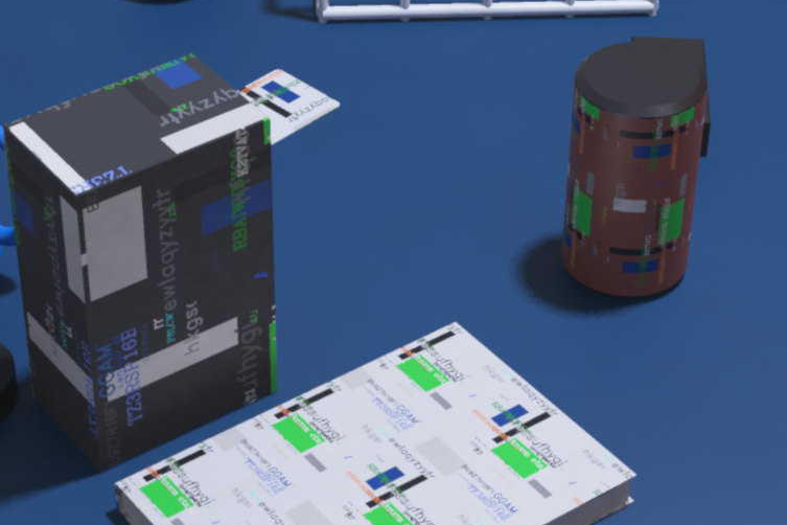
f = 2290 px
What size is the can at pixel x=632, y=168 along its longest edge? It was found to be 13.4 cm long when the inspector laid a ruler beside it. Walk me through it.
Physical size: about 13.4 cm (as stated)
Answer: 13.4 cm
